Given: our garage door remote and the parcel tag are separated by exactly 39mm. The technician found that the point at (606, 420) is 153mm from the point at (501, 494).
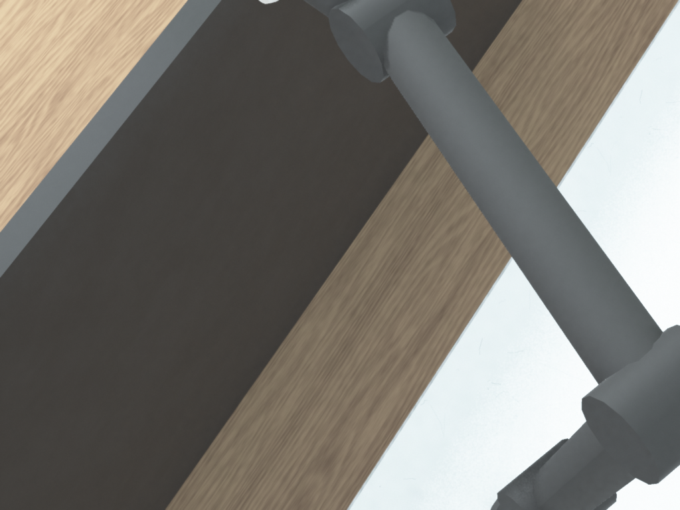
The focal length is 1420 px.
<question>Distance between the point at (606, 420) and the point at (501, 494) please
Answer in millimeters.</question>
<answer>From what you told me, 153mm.</answer>
